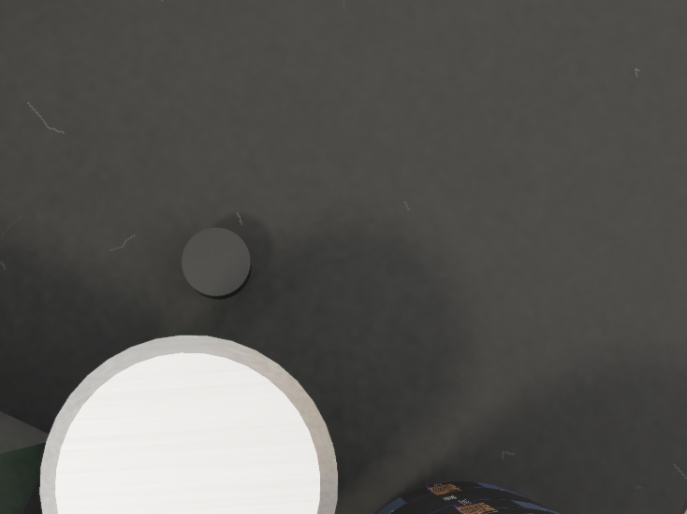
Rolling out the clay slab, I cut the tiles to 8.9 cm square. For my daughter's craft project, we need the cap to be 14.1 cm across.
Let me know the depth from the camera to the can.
33.8 cm
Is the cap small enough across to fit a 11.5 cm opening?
yes
